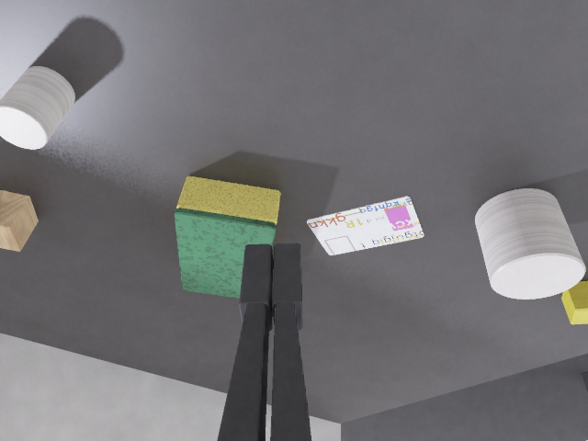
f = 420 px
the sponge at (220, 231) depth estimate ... 31 cm
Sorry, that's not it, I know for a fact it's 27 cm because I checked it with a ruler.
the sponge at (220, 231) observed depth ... 27 cm
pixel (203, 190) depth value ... 27 cm
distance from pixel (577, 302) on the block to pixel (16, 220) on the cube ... 42 cm
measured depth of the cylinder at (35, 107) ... 21 cm
